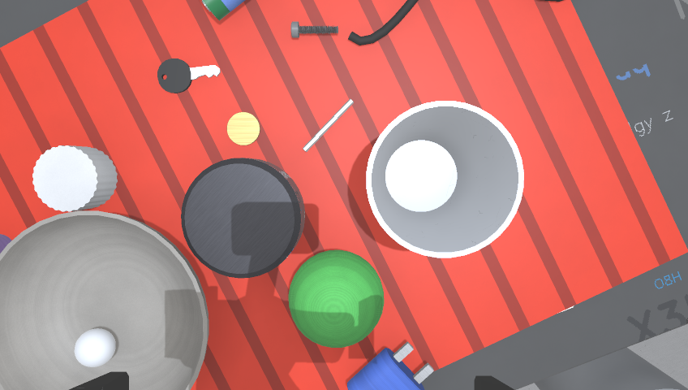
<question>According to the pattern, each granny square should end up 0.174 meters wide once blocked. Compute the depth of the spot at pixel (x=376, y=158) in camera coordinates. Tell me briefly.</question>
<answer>Close to 0.274 meters.</answer>
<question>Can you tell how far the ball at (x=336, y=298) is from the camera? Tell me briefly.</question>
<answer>Maybe 0.314 meters.</answer>
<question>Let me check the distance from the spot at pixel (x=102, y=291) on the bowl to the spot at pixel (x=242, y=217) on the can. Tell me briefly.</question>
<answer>I get 0.136 meters.</answer>
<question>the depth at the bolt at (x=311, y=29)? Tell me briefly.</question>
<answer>That's 0.361 meters.</answer>
